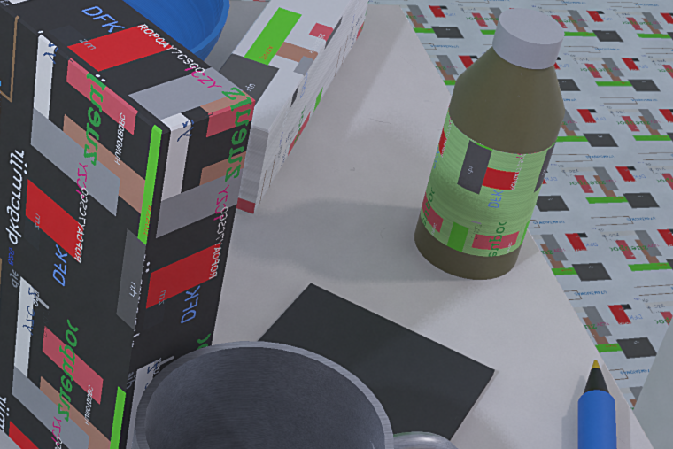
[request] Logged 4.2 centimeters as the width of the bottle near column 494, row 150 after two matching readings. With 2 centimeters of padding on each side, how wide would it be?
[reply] That comes to 8.2 centimeters.
